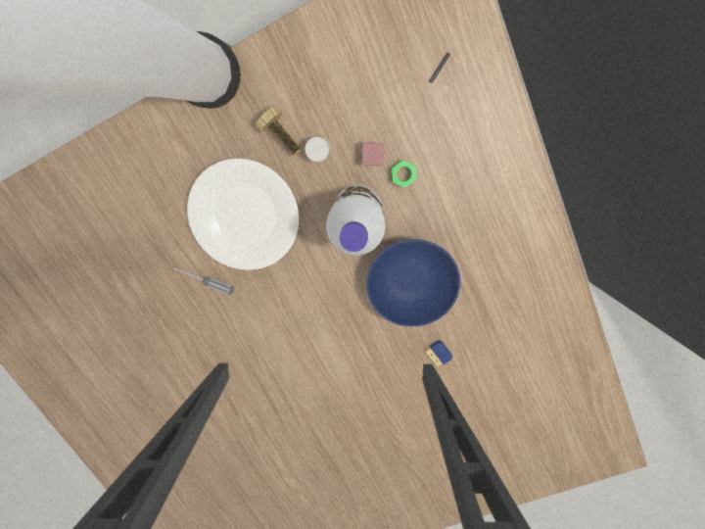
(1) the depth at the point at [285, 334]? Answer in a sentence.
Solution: I'd say 64.9 centimetres.
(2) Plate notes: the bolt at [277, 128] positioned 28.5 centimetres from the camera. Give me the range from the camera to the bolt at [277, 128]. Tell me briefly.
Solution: Using the given value, 28.5 centimetres.
